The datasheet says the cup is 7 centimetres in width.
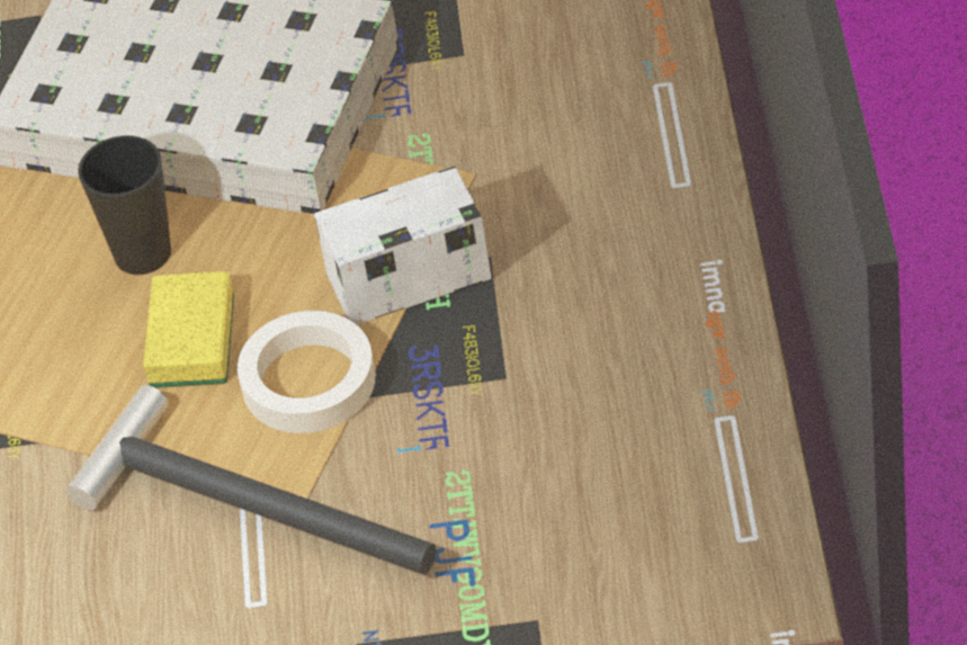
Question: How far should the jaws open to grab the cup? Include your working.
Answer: Physical size ≈ 7.0 cm (given)
Answer: 7.0 cm
